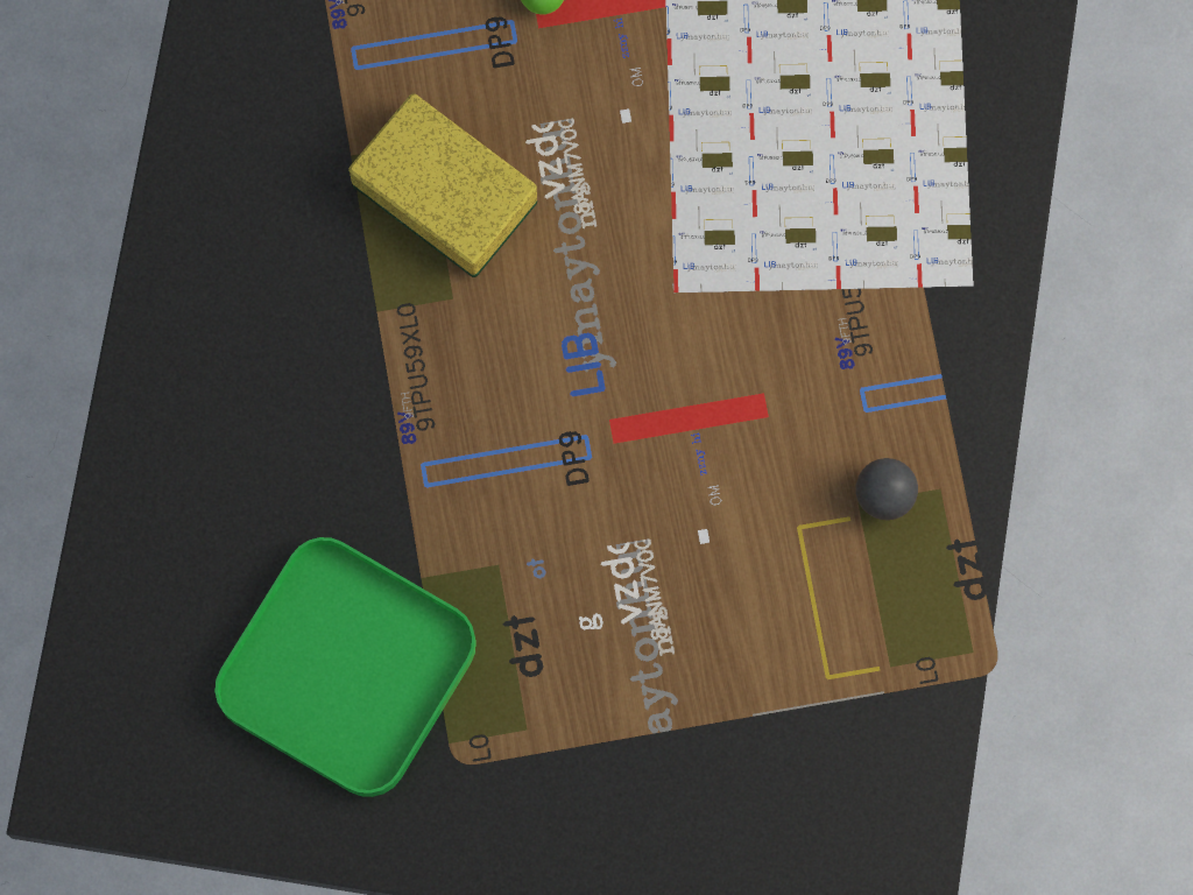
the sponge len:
0.12 meters
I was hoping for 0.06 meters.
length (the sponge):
0.12 meters
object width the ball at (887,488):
0.04 meters
